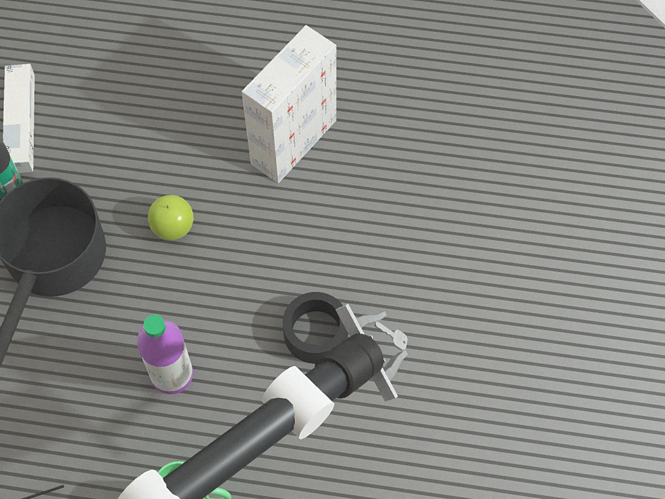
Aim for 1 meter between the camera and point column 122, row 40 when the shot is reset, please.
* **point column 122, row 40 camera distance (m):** 2.2
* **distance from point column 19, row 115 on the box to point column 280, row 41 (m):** 0.5
